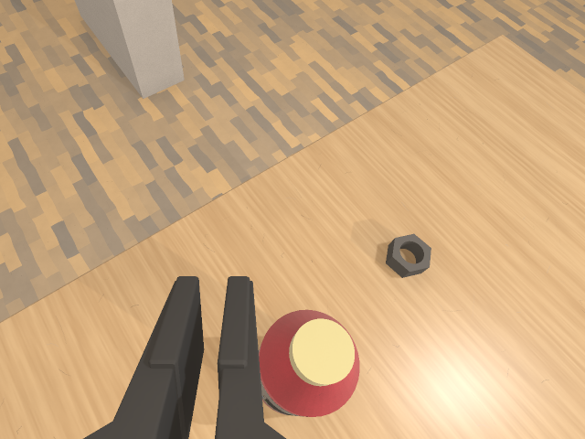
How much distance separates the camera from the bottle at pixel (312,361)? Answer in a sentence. I'd estimate 7.1 inches.
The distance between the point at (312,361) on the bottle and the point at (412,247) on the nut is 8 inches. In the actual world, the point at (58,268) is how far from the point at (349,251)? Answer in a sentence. I get 41.3 inches.
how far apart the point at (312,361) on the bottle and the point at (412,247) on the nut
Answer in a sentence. The stated value is 8 inches.
